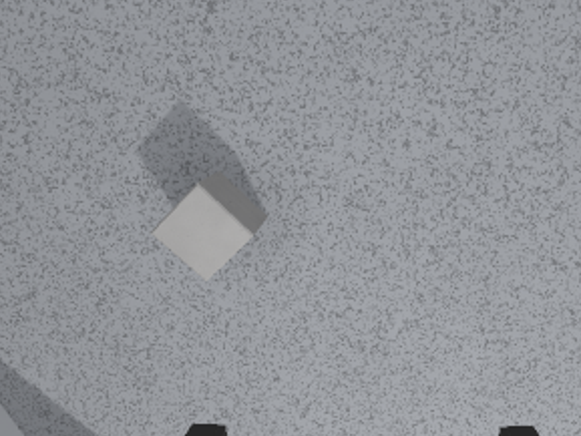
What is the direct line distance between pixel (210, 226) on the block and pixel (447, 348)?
About 0.19 m

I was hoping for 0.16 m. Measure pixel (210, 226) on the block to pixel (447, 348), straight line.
About 0.19 m

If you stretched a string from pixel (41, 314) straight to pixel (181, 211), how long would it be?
About 0.16 m

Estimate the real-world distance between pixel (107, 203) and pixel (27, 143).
About 0.06 m

